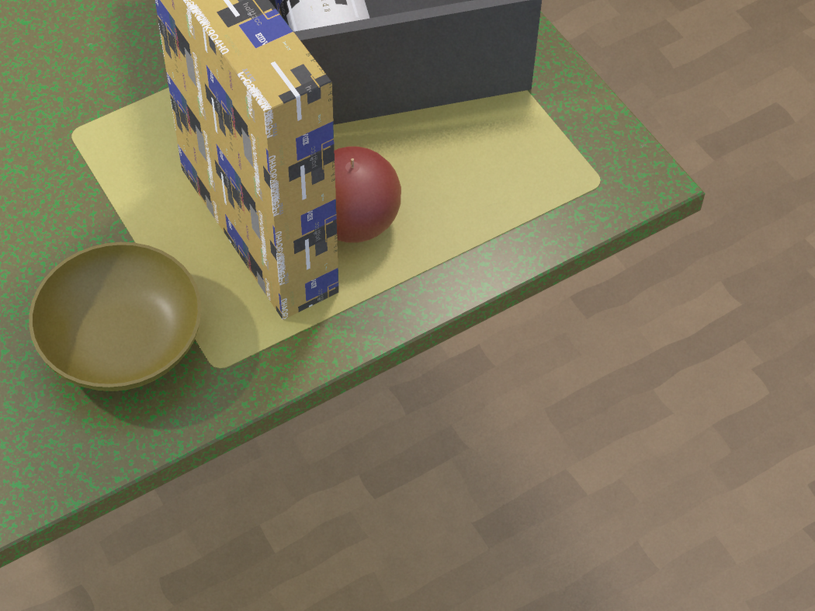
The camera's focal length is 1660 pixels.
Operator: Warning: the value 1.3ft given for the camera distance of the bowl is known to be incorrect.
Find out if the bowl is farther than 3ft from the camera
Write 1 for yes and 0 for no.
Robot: 1
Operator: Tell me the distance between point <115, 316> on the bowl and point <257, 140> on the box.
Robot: 0.8ft
